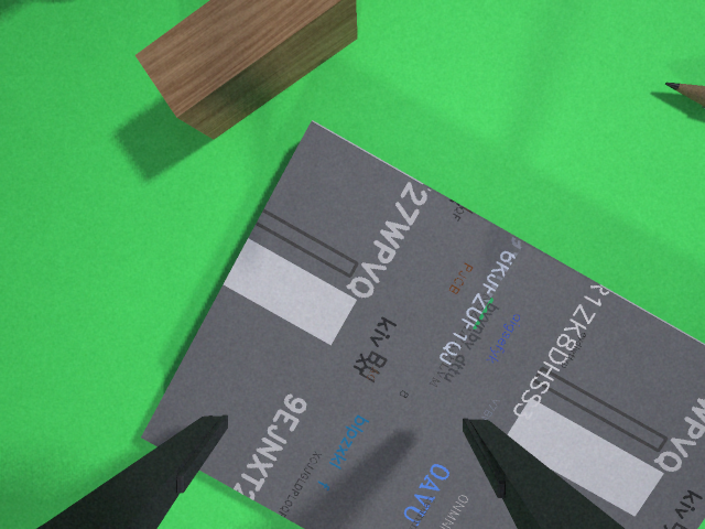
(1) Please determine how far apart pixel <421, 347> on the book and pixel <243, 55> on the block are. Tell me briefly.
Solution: 13.1 centimeters
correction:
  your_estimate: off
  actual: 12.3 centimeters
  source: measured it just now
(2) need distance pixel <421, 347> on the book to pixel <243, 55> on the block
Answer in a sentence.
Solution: The answer is 12.3 centimeters.
